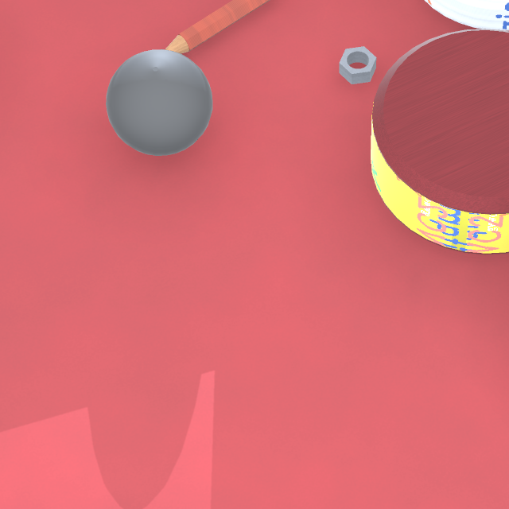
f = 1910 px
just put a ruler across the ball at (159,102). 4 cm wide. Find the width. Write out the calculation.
Actual span ≈ 4.0 cm, as given
Answer: 4.0 cm
